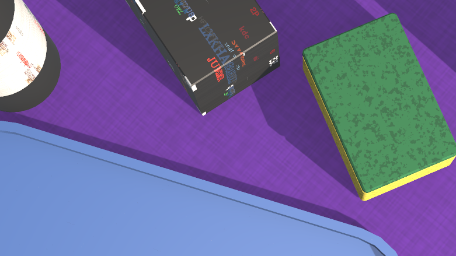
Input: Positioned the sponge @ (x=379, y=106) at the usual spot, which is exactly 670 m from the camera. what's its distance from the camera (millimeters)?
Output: Roughly 674 mm. The 670 m figure must have the wrong number or unit.
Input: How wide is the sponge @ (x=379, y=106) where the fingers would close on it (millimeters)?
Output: Something like 66 mm.
